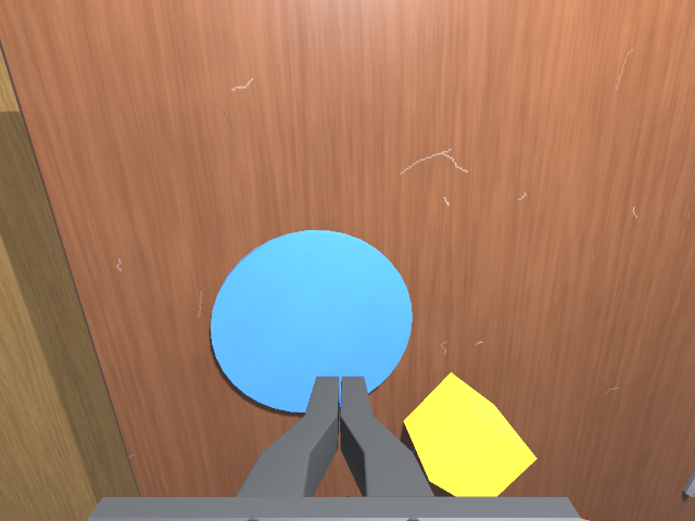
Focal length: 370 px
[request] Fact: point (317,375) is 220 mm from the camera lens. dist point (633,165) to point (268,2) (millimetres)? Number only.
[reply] 218
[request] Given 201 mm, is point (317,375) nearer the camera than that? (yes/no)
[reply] No
